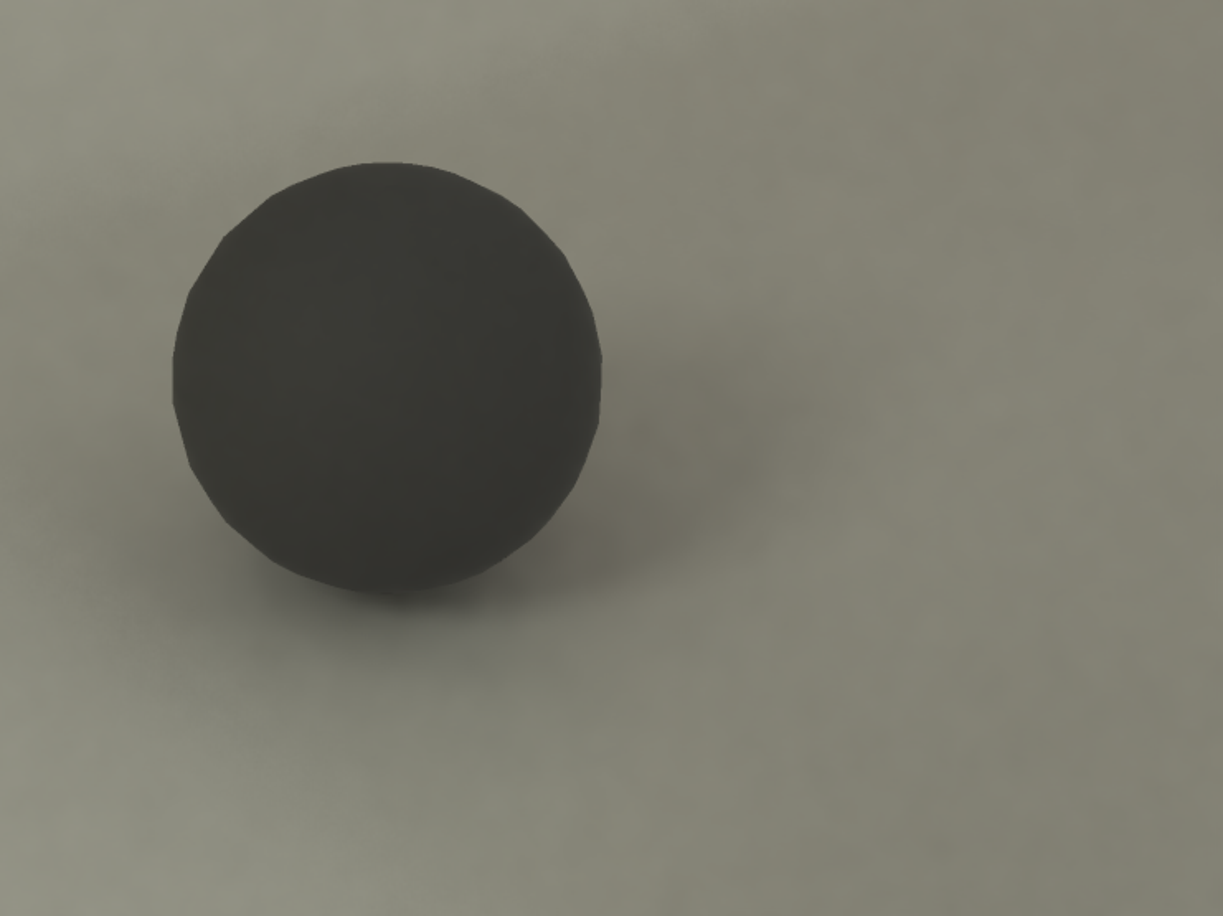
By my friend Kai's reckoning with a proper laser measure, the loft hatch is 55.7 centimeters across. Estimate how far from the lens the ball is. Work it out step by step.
Physical size ≈ 3.9 cm
Edges: (182, 433), (595, 322)
Apparent size = √((595 - 182)² + (433 - 322)²) = 428 px
Focal length ≈ 5090 px
Depth = focal length · physical size / apparent size = 5090 · 3.9 / 428 = 46.4 cm
